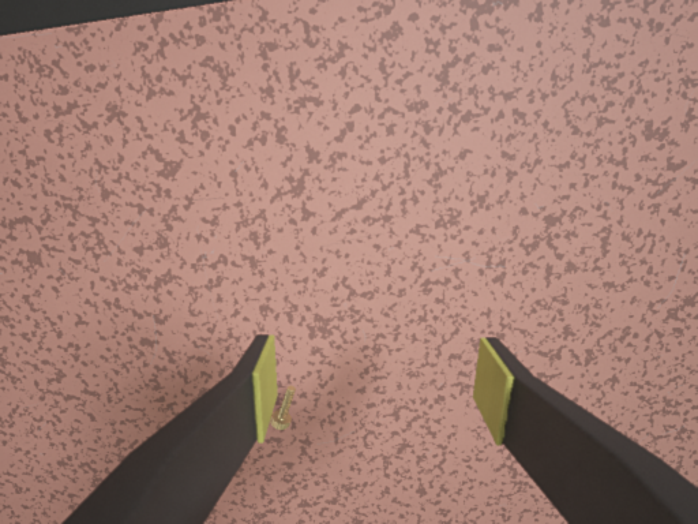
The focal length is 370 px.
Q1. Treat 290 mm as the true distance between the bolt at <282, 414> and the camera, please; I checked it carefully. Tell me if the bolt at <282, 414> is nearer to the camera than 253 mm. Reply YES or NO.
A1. NO

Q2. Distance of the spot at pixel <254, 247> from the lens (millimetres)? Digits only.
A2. 263

